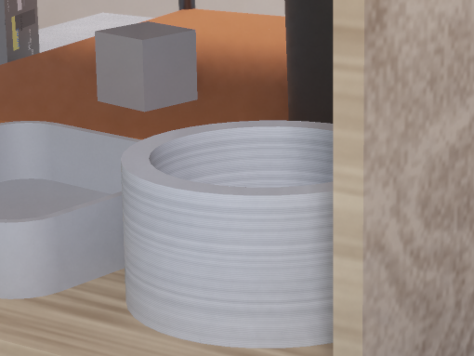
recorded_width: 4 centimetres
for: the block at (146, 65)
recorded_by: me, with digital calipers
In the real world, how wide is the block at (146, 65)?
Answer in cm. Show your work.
Actual span ≈ 4.0 cm (as stated)
No estimate is needed, so the answer is 4.0 cm.
